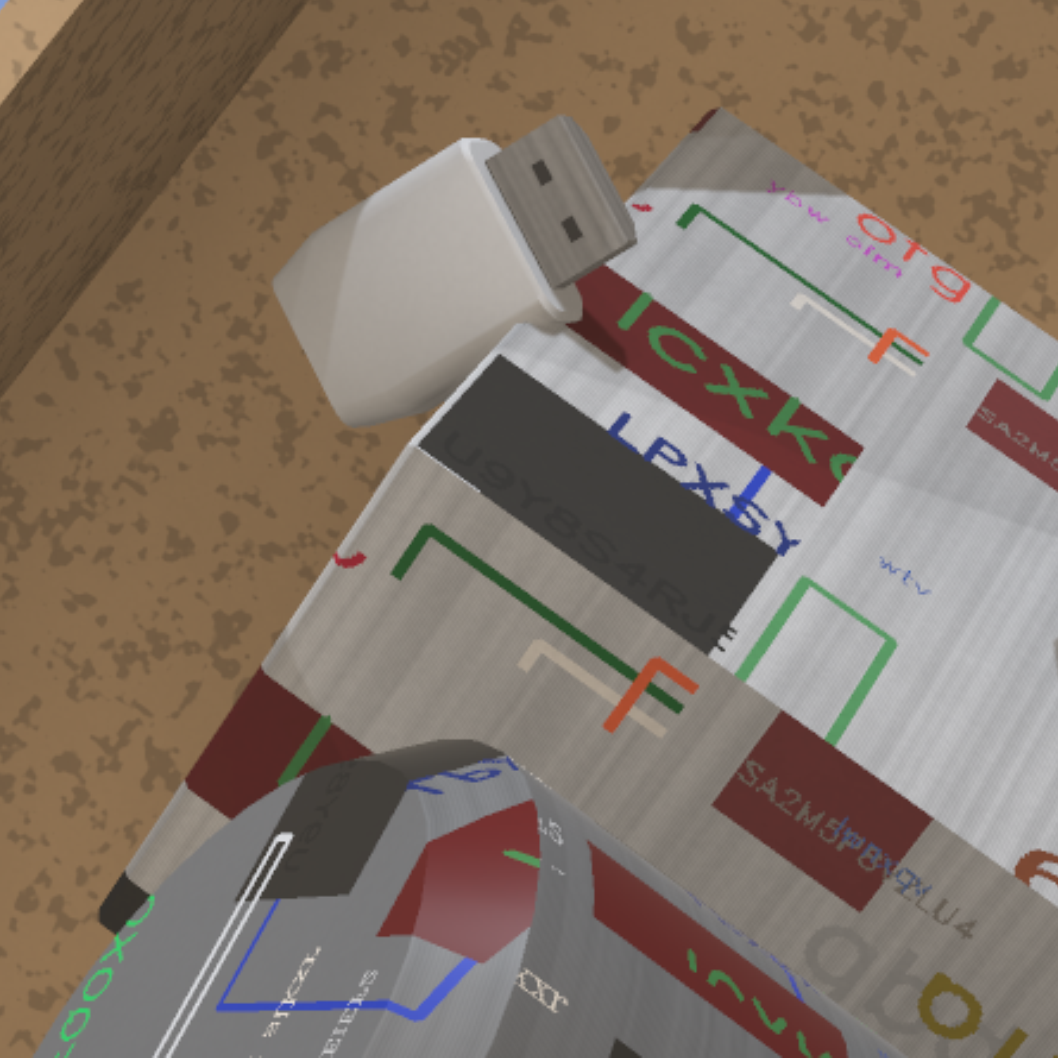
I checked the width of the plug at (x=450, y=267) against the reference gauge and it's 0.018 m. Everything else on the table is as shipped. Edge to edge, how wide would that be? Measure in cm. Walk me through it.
Actual span = 1.8 cm (as stated)
Answer: 1.8 cm
